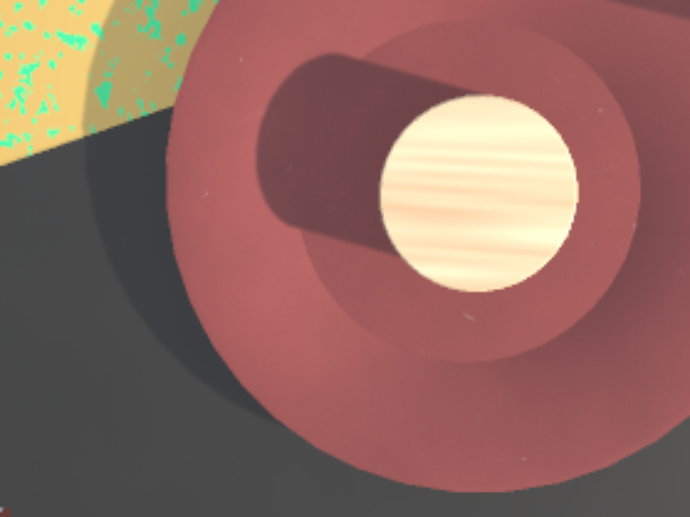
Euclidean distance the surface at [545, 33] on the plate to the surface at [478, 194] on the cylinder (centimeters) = 5.3
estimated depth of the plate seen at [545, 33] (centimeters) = 21.9
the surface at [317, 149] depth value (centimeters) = 24
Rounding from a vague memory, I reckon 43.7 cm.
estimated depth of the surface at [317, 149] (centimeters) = 24
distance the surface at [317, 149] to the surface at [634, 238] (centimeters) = 10
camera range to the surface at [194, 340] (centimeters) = 26.6
